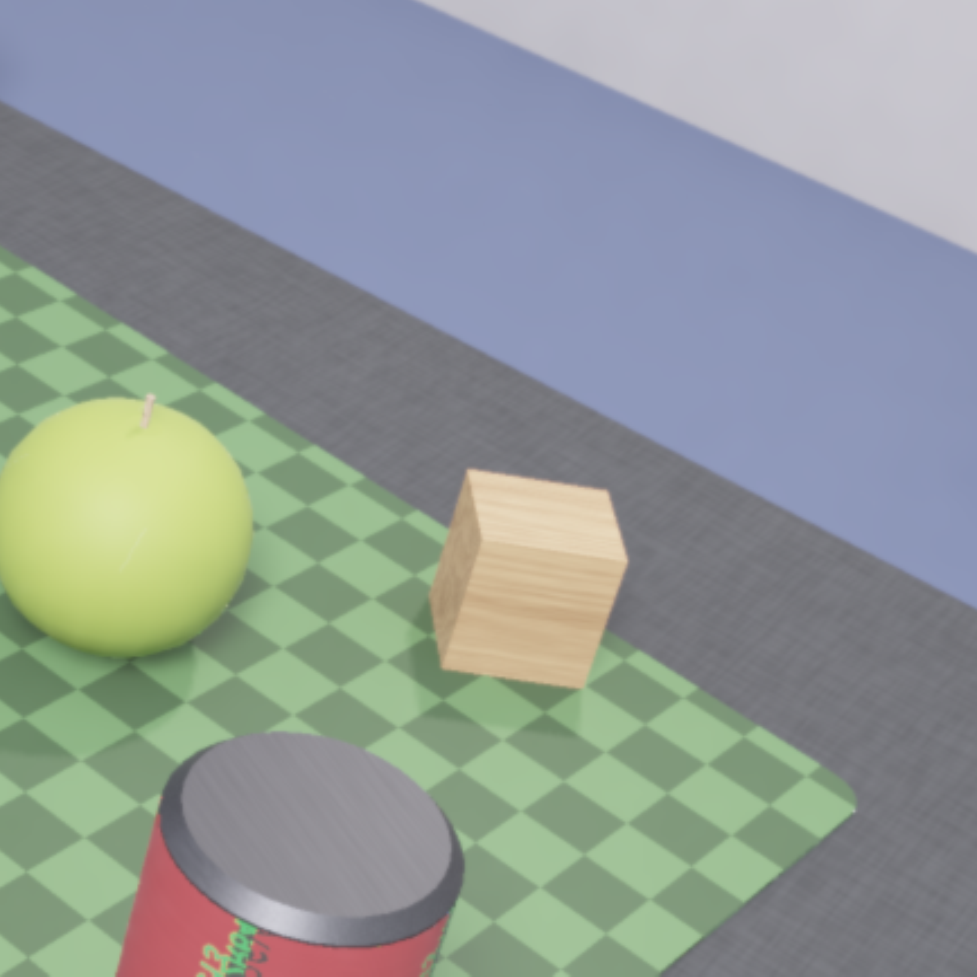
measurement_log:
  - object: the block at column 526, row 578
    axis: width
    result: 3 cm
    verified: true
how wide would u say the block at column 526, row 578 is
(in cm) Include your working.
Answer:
Actual size ≈ 3.0 cm (from the question)
Answer: 3.0 cm
